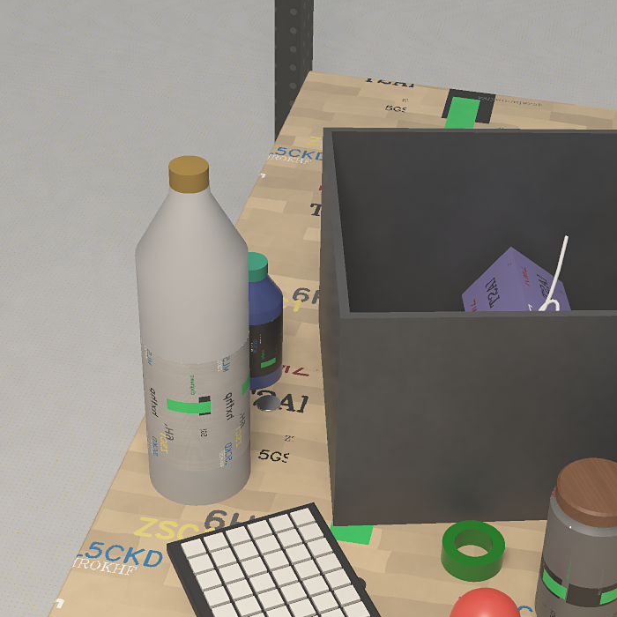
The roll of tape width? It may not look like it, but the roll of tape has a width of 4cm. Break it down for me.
Real span = 4.0 cm (given)
So the width is 4.0 cm.
